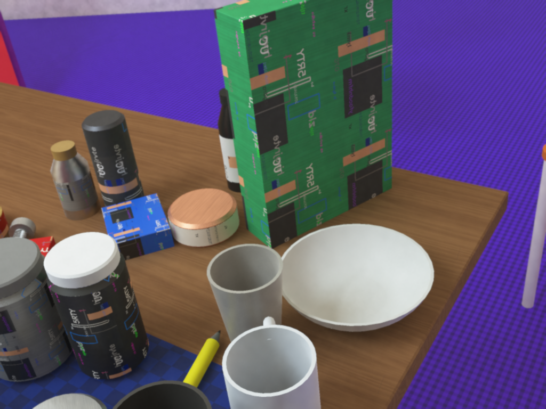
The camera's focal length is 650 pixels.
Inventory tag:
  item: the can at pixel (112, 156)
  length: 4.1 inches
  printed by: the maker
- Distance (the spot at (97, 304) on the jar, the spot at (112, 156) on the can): 9.7 inches
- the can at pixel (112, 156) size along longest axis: 4.1 inches
